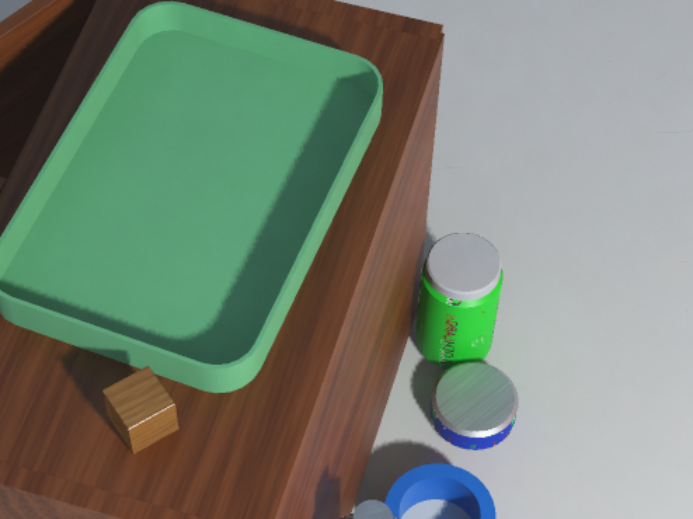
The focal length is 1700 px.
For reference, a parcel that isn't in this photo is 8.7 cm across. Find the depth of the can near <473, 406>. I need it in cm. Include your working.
Real size ≈ 8.3 cm
Edge pixels: (431, 397), (515, 414)
Size in pixels = √((515 - 431)² + (414 - 397)²) = 86 px
Depth = focal length × real size / size in pixels = 1700 × 8.3 / 86 = 164.1 cm
